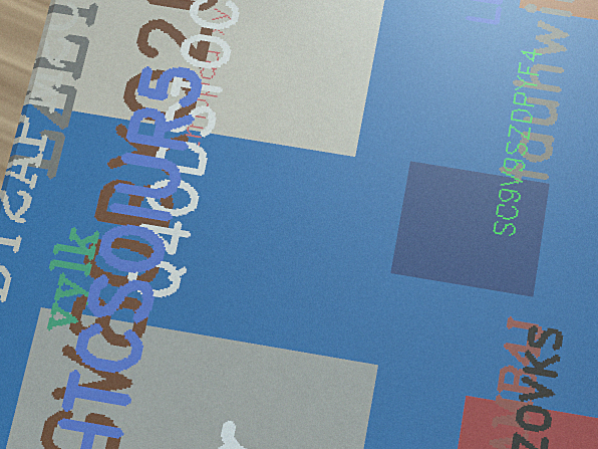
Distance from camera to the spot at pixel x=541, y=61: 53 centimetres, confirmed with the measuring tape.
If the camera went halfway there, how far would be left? 26.5 centimetres.
